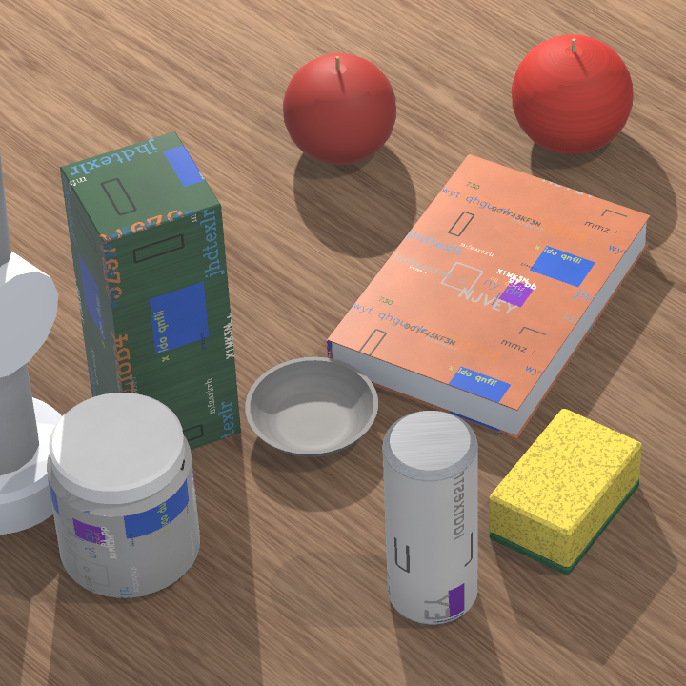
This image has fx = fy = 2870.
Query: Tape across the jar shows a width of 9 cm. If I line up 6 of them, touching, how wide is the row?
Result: That would be 54 cm.
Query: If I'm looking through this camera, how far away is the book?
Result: The camera is 203 cm from the book.
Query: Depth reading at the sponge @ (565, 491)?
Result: The camera is 188 cm from the sponge @ (565, 491).
